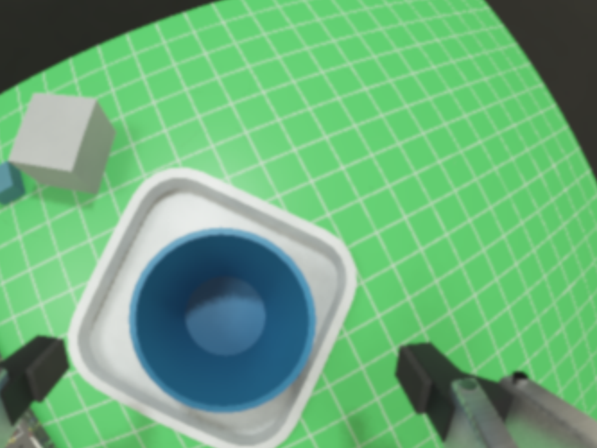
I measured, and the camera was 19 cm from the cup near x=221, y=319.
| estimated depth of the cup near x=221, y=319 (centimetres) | 19 |
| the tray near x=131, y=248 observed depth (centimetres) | 19.3 |
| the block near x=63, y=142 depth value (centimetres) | 16.1 |
